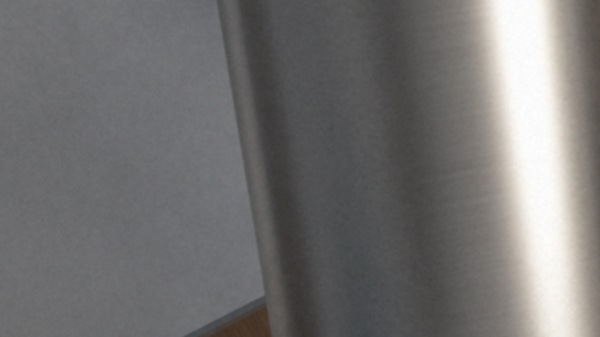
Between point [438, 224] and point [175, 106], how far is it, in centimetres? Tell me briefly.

About 32.7 cm apart.

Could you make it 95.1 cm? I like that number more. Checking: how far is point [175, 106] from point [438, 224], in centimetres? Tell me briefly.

approx 32.7 cm

